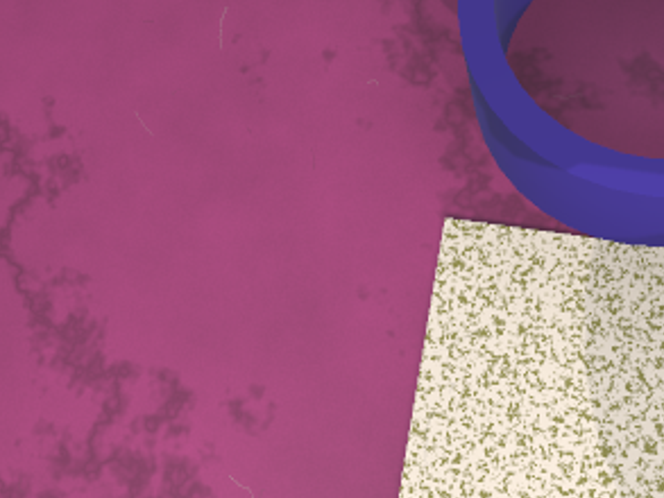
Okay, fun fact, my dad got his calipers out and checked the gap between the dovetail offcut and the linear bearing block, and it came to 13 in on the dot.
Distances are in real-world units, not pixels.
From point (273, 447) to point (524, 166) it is 3.9 in.
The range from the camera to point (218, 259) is 10.8 in.
